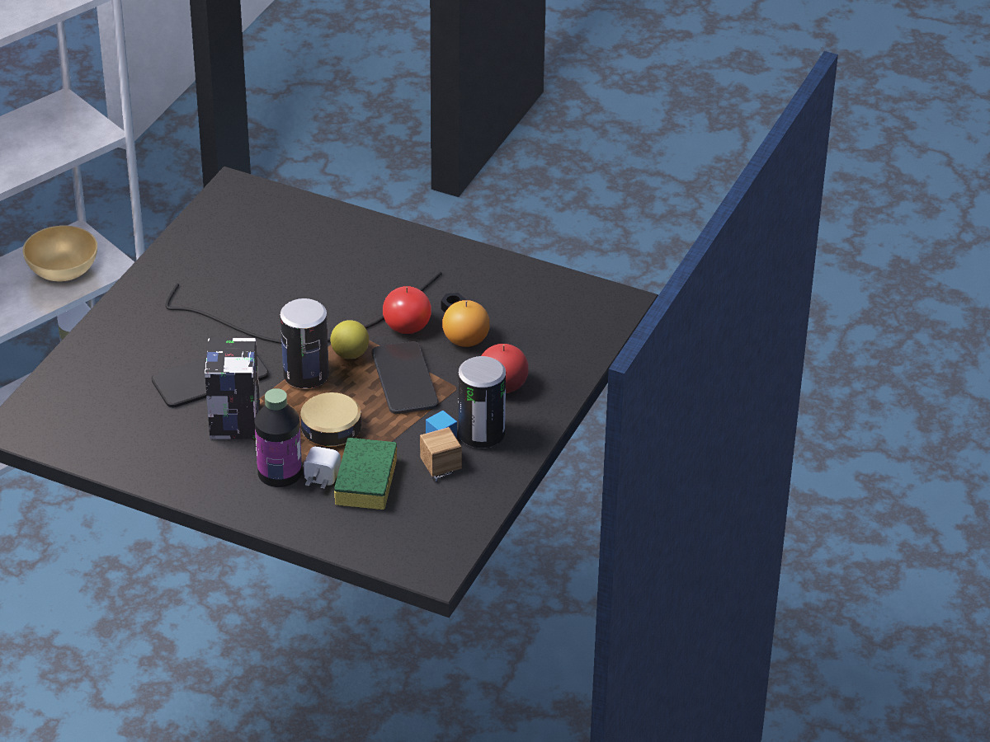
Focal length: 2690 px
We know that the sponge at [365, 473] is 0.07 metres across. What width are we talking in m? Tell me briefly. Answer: In reality, the sponge at [365, 473] is 0.07 metres wide.
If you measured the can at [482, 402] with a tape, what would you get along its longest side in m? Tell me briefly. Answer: Along its longest axis, the can at [482, 402] measures 0.12 metres.
